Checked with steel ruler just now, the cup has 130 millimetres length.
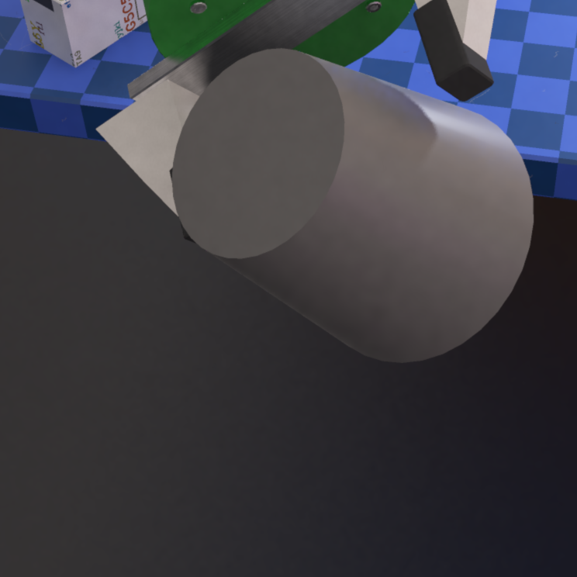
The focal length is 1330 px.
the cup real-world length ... 130 millimetres
